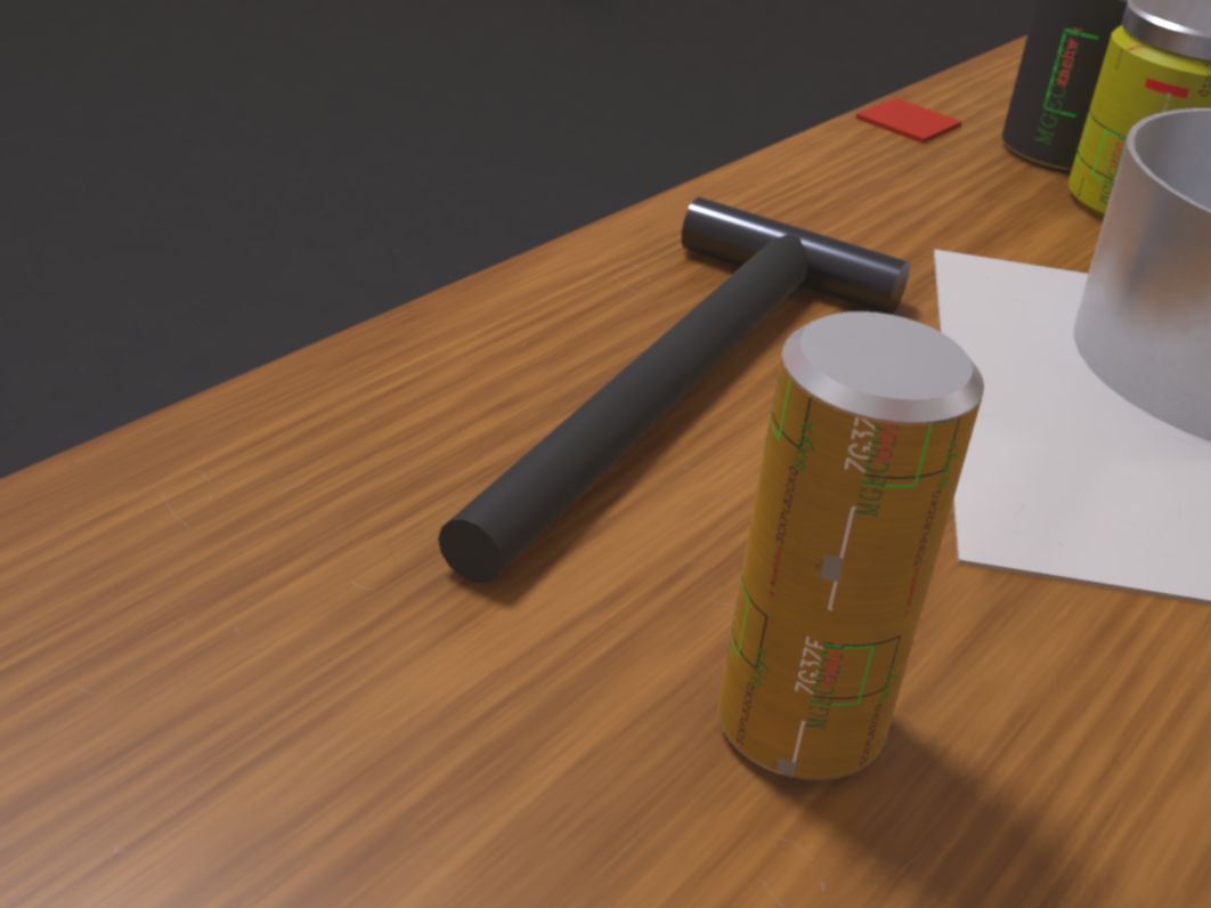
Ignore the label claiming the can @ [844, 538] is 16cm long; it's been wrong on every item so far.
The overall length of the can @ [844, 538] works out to 14cm.
